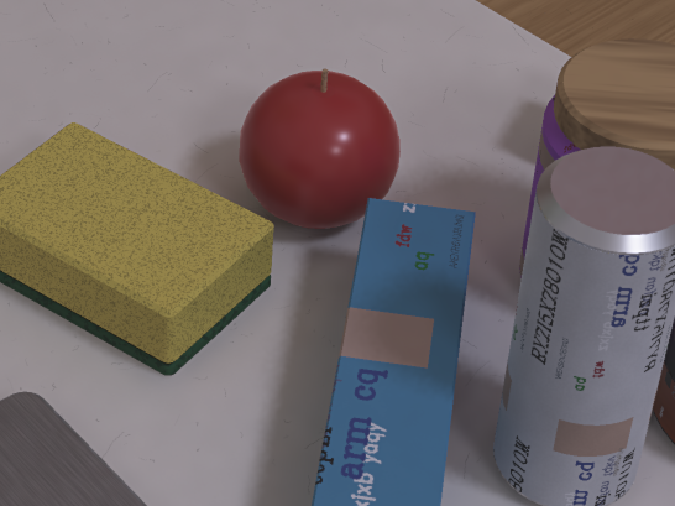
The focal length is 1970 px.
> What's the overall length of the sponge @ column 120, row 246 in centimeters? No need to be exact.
Maybe 11 centimetres.
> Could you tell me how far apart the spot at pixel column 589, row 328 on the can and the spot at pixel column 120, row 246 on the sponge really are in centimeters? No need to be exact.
Close to 20 centimetres.
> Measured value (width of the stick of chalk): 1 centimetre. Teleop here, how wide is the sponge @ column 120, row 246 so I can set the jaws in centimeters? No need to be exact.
roughly 8 centimetres
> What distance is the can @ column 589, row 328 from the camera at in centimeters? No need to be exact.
Estimated at 65 centimetres.
